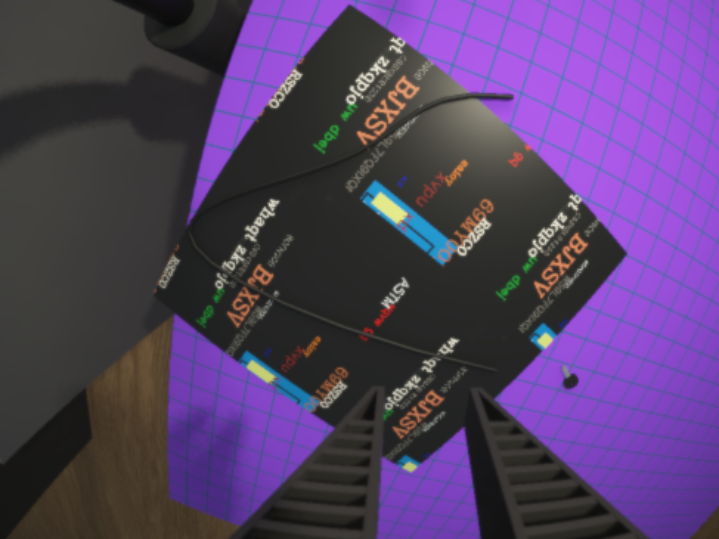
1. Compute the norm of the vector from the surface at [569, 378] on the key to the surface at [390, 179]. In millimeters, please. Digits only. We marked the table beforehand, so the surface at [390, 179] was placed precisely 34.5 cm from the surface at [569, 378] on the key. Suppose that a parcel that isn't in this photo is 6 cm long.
345
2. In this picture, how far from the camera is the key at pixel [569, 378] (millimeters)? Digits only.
445
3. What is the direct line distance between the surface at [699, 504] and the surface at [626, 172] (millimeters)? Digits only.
813
